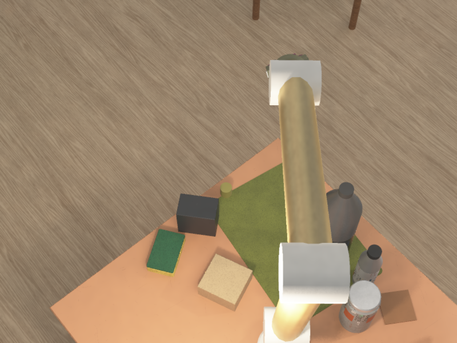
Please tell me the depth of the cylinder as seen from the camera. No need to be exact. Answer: 1.8 m
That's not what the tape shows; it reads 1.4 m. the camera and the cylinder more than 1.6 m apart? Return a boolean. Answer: false
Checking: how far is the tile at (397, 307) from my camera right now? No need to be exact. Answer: 1.3 m
